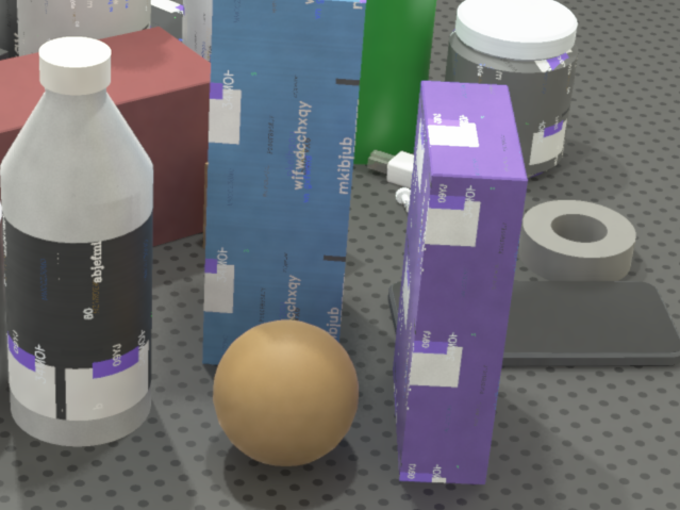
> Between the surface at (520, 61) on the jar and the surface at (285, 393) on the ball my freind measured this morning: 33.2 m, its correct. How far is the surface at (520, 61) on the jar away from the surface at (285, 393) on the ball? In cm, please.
33.2 m can't be right. It looks like about 33.2 centimeters.
